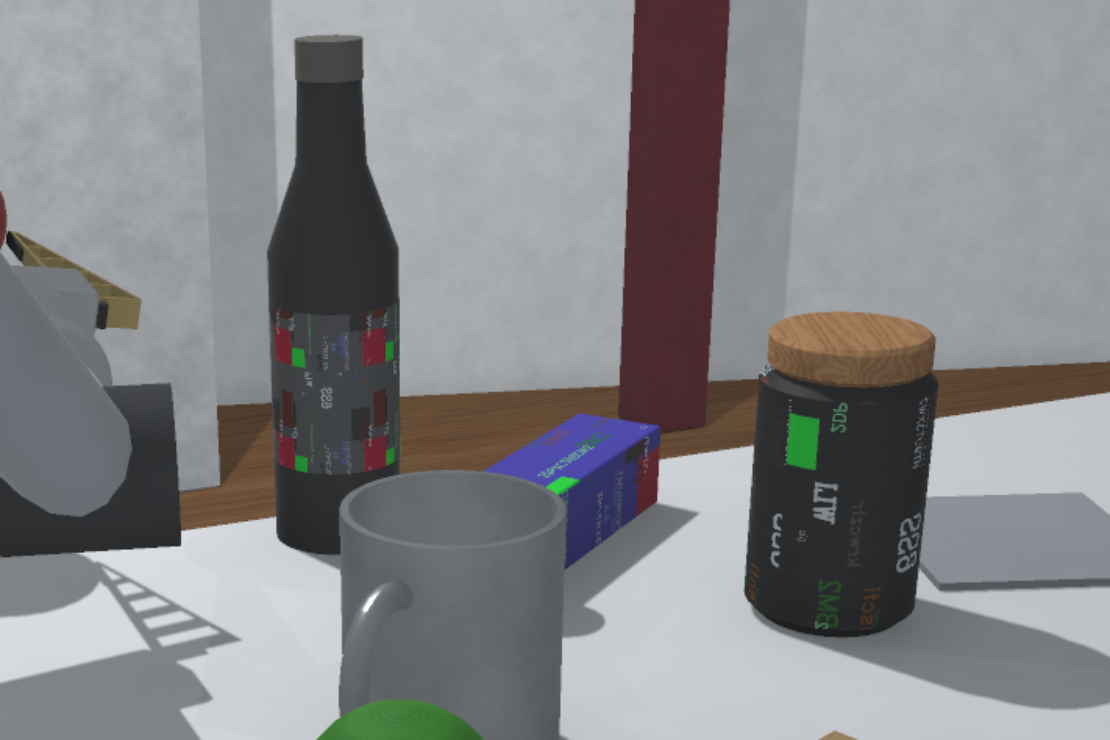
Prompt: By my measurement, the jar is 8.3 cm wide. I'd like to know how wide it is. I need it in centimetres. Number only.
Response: 8.3

